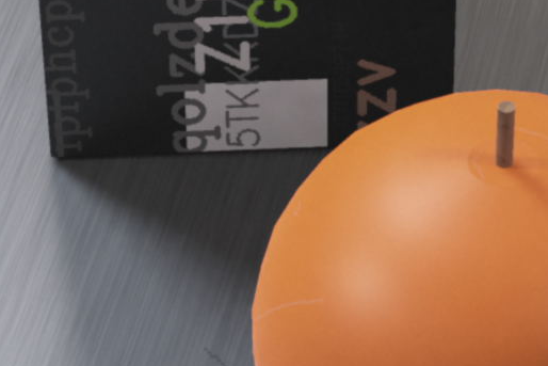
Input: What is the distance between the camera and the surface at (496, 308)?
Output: Close to 46.7 centimeters.
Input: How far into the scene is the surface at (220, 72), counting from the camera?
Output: Estimated at 56.9 centimeters.
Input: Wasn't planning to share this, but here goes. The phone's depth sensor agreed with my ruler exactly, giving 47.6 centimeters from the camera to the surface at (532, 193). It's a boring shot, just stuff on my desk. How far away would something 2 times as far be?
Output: That would be 95.2 centimeters.
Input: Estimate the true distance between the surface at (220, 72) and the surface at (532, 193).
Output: 10.5 centimeters
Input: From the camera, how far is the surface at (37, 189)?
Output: That's 57.5 centimeters.
